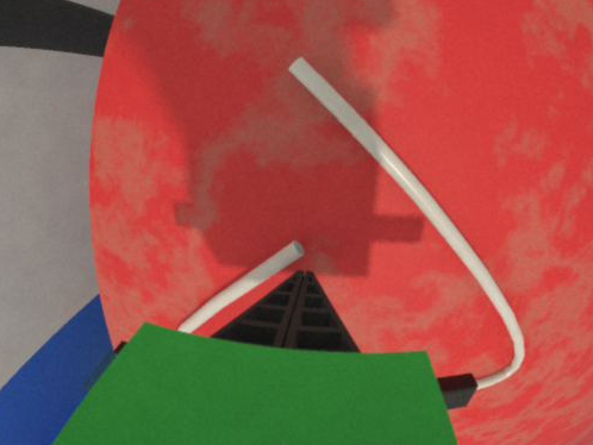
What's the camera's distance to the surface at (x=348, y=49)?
3.4 inches
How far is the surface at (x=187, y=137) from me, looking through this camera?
4.3 inches
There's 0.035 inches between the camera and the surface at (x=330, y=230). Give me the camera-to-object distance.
Roughly 4.5 inches. The 0.035 inches figure must have the wrong number or unit.
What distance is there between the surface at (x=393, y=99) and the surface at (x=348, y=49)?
1 inch
